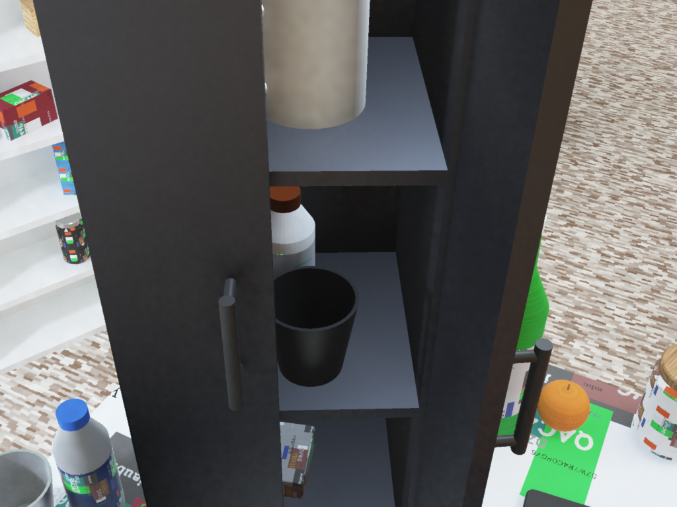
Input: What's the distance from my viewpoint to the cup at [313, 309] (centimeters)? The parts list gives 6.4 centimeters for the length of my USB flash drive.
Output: 71.3
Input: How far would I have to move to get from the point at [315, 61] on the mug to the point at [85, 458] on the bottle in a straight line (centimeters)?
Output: 47.5
